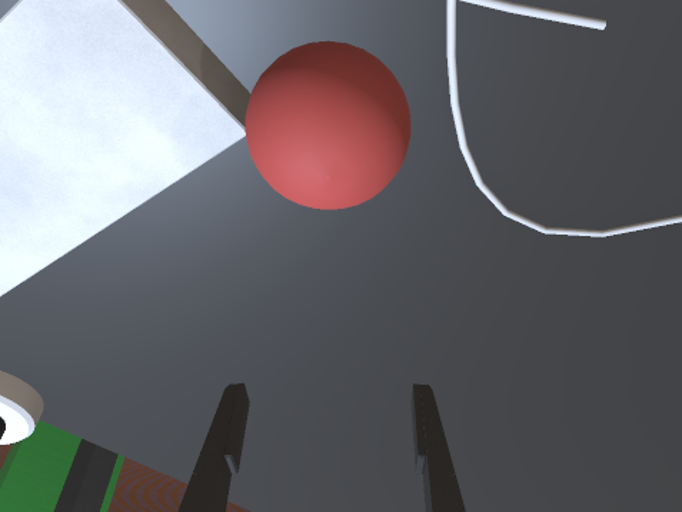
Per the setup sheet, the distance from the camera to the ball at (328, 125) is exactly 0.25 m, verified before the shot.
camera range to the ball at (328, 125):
0.25 m
